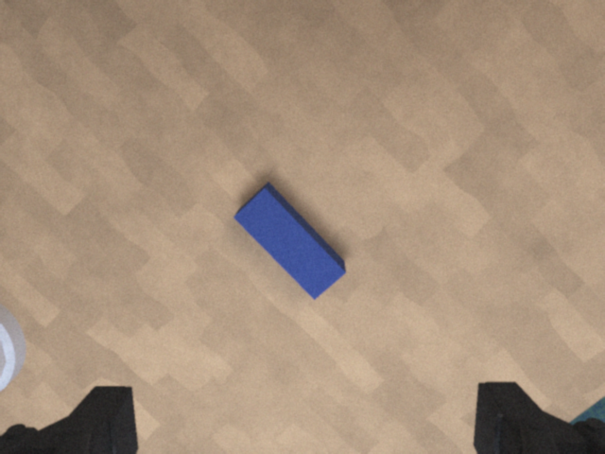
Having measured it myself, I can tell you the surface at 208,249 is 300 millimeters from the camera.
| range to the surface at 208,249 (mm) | 300 |
